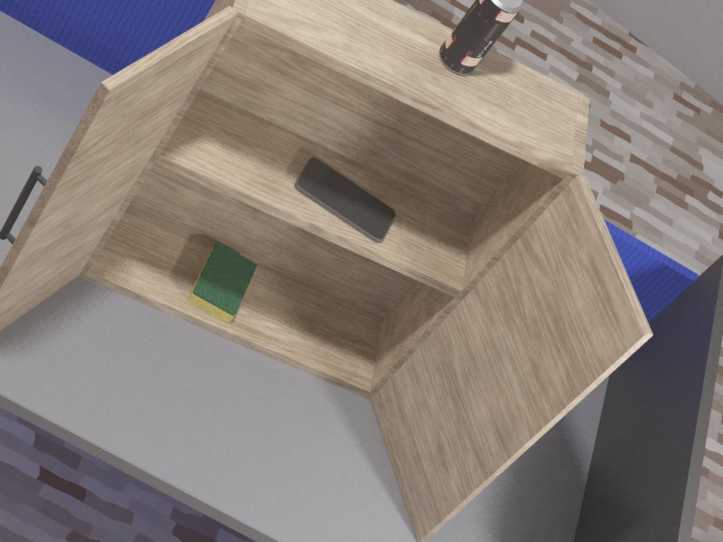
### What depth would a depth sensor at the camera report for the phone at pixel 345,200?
244 centimetres

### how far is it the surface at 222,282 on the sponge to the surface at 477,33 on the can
64 centimetres

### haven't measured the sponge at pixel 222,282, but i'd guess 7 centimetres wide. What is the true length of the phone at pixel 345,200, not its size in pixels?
15 centimetres

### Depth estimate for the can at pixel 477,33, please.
219 centimetres

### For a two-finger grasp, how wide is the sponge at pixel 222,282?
8 centimetres

